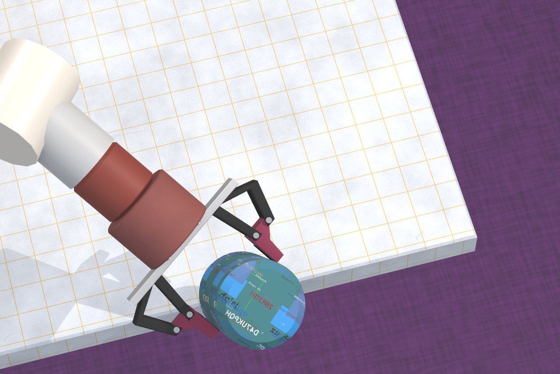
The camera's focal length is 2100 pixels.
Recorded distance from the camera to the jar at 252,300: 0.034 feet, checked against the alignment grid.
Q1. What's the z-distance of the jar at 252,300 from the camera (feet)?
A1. 0.034 feet can't be right. It looks like about 5 feet.

